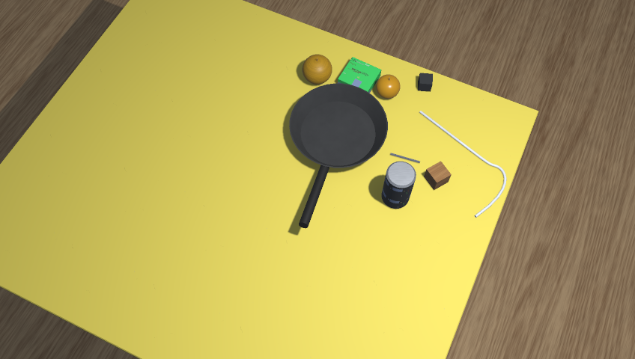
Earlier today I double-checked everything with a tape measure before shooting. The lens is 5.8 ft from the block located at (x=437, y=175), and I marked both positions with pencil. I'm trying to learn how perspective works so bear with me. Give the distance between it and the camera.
5.8 ft

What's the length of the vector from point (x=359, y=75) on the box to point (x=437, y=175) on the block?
Approximately 1.4 ft

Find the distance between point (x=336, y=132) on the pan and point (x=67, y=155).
Approximately 2.6 ft

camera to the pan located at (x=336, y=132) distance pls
Approximately 6.2 ft

